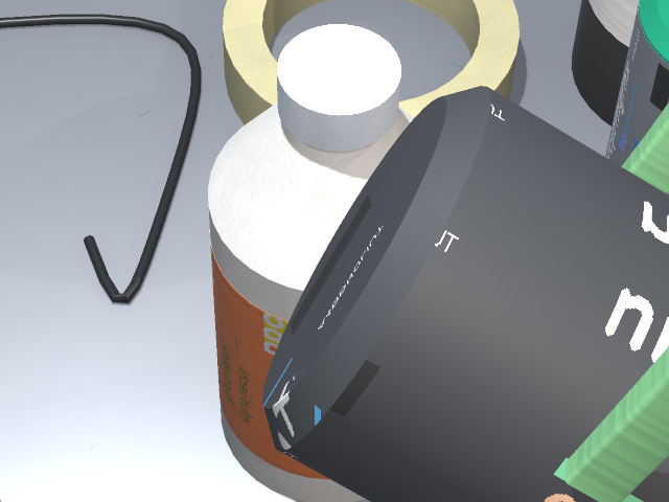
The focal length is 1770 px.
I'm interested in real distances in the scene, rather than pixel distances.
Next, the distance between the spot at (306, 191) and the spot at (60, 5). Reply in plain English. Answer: That's roughly 24.8 centimeters.
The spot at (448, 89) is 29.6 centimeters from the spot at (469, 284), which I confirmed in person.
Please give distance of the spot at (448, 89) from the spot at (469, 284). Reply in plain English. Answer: From what you told me, 29.6 centimeters.
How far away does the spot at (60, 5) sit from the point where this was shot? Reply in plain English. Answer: The camera is 65.3 centimeters from the spot at (60, 5).
